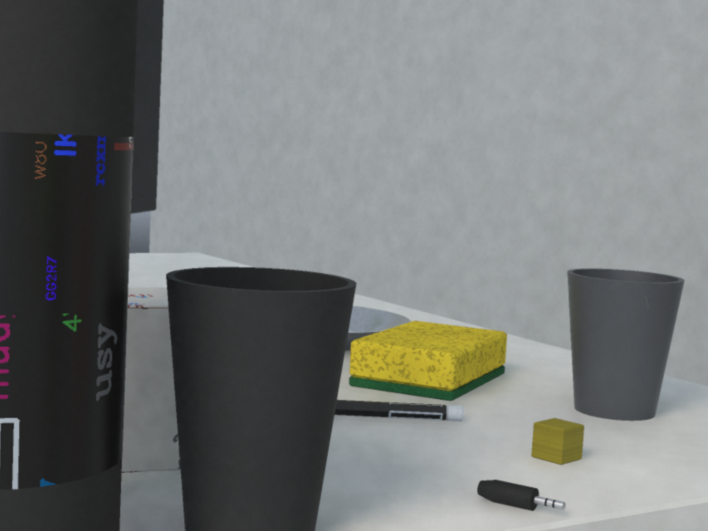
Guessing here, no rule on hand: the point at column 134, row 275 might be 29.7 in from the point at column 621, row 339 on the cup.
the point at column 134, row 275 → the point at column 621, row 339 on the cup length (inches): 26.5
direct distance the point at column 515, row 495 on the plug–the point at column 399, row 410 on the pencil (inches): 6.4
